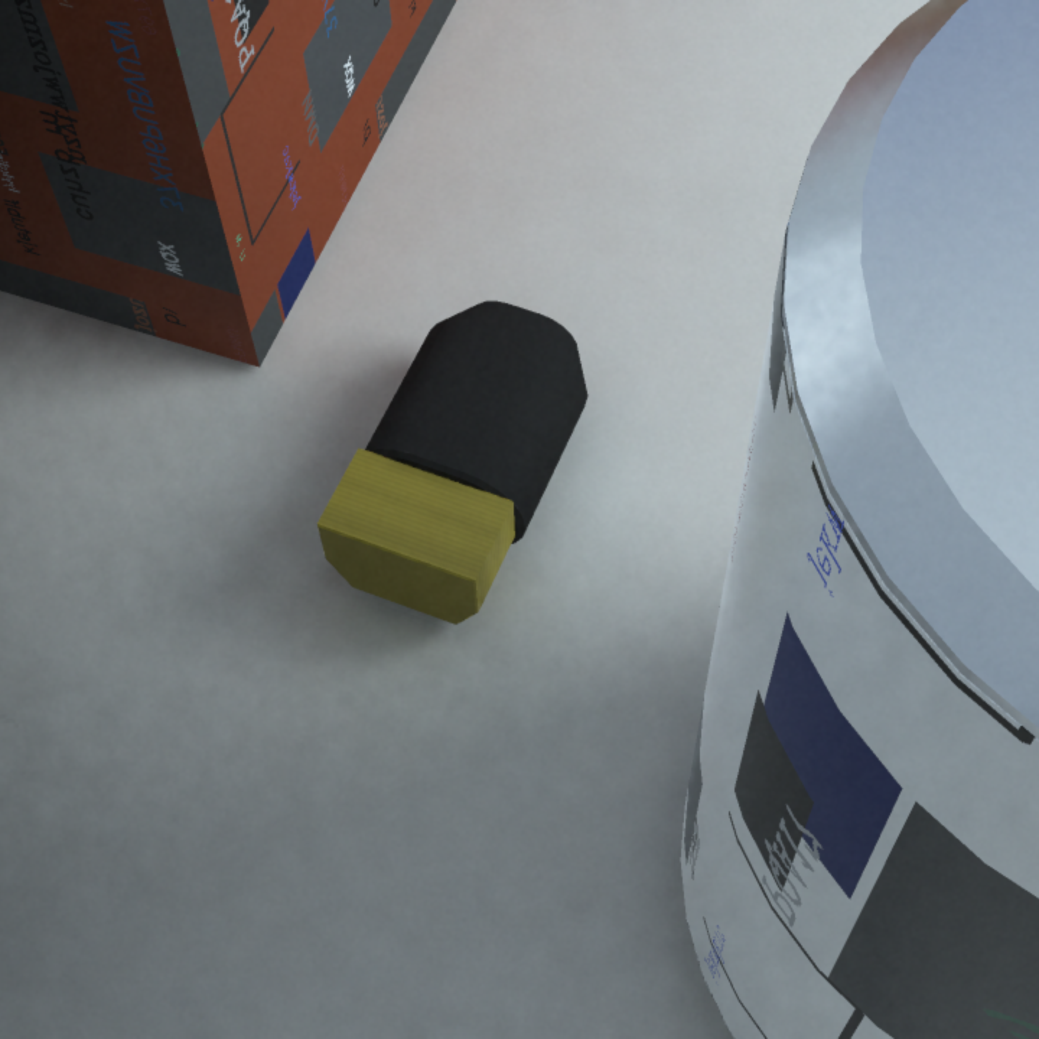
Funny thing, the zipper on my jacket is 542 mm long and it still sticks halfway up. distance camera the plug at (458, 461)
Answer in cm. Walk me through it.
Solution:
Real size ≈ 4.1 cm
Opposite edges: (382, 598), (538, 313)
Apparent size = √((538 - 382)² + (598 - 313)²) = 325 px
Focal length ≈ 1700 px
Depth = focal length · real size / apparent size = 1700 · 4.1 / 325 = 21.4 cm
